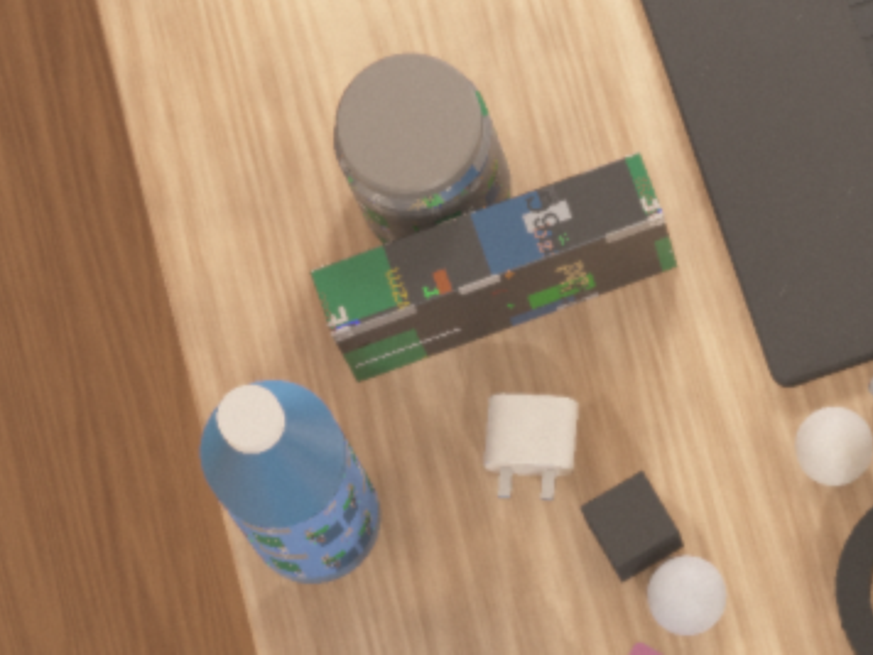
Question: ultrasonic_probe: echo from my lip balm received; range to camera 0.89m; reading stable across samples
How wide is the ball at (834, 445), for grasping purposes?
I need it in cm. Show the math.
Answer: Distance ~ 249.0 cm
Endpoints: (795, 446), (871, 446)
Span in the image = 871 - 795 = 76 px
Focal length ~ 4950 px
Real span = distance * span in the image / focal length = 249.0 * 76 / 4950 = 3.8 cm
